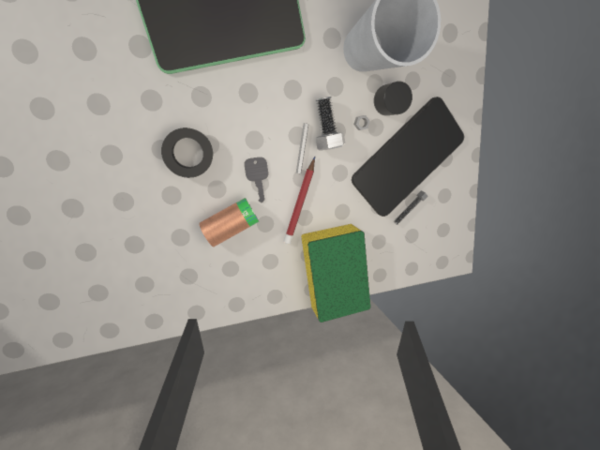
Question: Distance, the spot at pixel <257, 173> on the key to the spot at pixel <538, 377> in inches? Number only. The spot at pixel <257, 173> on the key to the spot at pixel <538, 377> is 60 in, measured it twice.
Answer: 60

